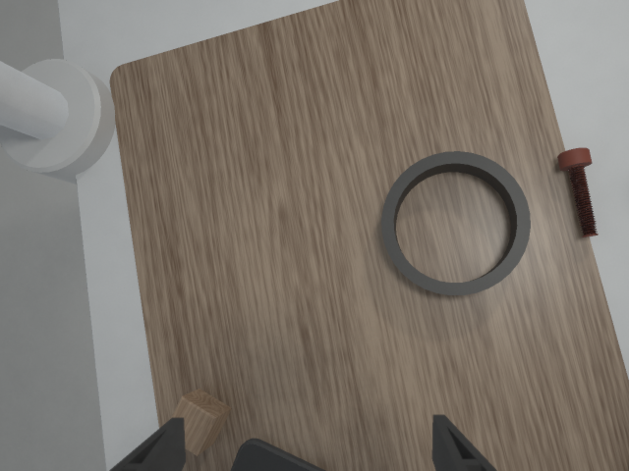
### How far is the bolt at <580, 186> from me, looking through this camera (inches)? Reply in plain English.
The camera is separated from the bolt at <580, 186> by 11.8 in.

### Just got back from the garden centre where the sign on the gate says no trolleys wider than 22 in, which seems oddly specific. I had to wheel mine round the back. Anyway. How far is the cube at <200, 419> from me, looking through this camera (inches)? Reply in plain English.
Seen from the camera, the cube at <200, 419> lies at a depth of 12.7 in.

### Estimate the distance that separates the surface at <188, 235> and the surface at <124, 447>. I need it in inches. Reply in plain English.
Taking depth into account, the surface at <188, 235> and the surface at <124, 447> are 6.3 in apart.

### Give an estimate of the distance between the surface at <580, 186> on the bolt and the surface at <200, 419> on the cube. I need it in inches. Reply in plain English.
Going straight from the surface at <580, 186> on the bolt to the surface at <200, 419> on the cube covers 11.2 in.

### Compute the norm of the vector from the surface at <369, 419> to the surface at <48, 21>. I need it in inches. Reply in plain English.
As the crow flies, the surface at <369, 419> to the surface at <48, 21> is 52.6 in.

